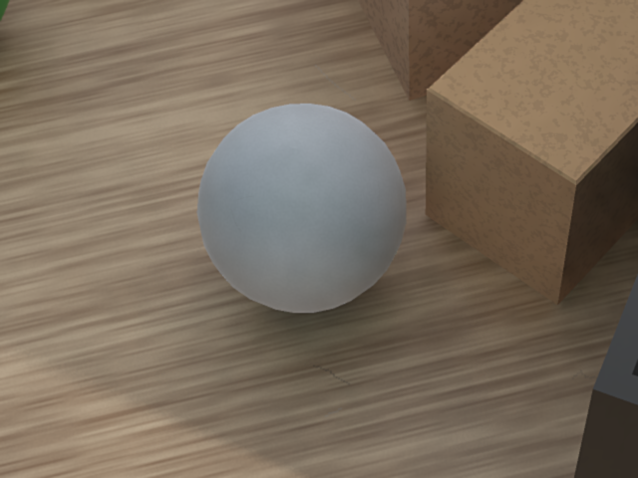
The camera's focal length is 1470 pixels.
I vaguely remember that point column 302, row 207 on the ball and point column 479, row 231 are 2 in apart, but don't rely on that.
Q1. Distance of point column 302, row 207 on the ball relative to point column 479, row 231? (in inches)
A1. about 3 in

